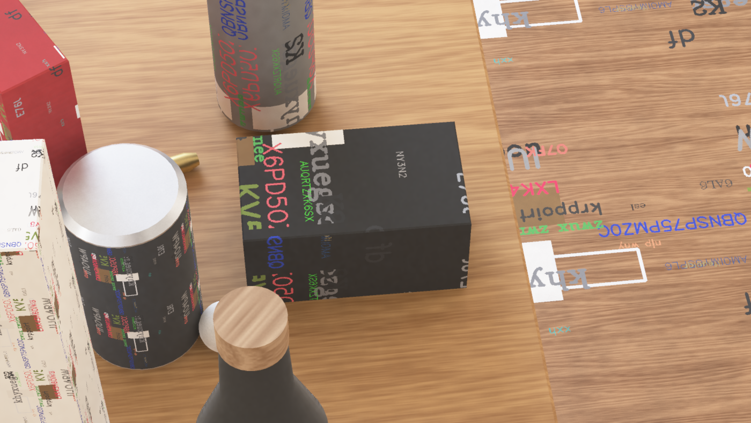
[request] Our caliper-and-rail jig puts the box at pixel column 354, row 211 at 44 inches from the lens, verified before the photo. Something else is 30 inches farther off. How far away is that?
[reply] 74 inches
